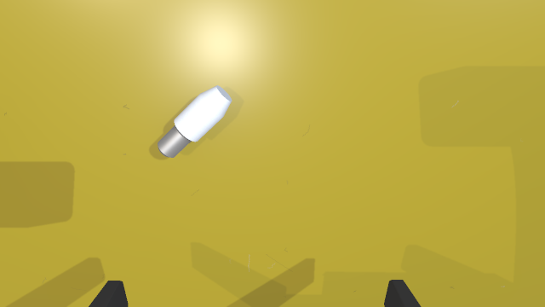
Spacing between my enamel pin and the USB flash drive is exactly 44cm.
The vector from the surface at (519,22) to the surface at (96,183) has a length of 18.8cm.
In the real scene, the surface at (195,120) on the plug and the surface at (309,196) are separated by 6.3cm, point to point.
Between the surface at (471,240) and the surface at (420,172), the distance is 4.9cm.
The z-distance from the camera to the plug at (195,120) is 11.9cm.
